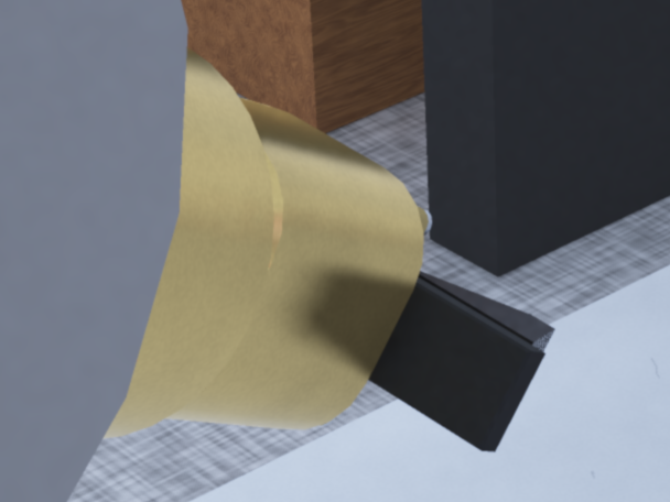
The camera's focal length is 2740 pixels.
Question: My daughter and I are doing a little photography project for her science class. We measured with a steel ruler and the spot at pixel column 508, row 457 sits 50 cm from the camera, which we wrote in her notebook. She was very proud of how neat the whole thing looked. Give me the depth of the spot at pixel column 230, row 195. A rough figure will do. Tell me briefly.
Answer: It's 28 cm away.

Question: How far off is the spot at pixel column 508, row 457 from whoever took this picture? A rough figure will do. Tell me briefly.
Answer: That's 50 cm.

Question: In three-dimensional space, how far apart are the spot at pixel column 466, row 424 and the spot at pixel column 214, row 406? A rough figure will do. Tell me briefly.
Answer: I get 3 cm.

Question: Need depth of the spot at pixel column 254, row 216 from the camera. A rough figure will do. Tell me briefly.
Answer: The depth is 28 cm.

